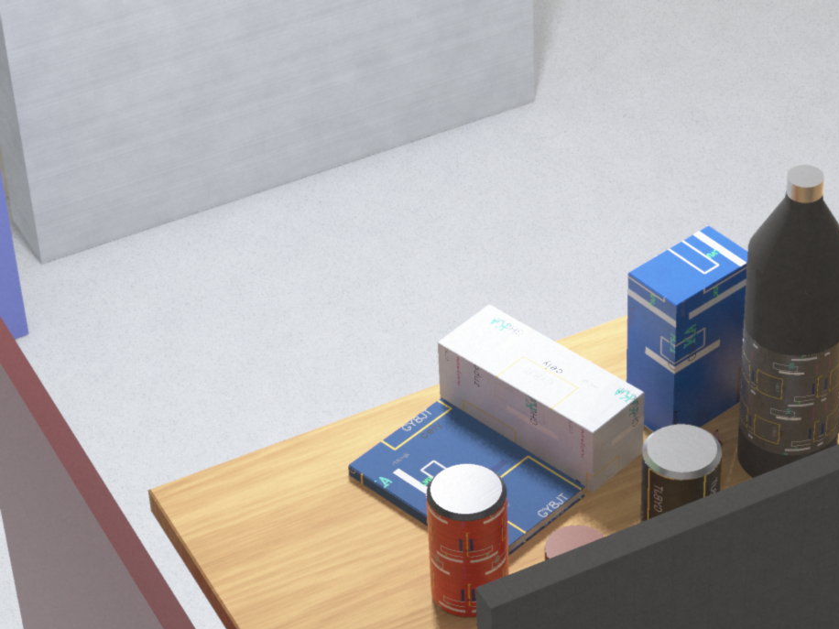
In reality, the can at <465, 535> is 0.06 metres wide.
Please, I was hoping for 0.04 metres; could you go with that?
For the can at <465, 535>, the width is 0.06 metres.
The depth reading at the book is 2.51 metres.
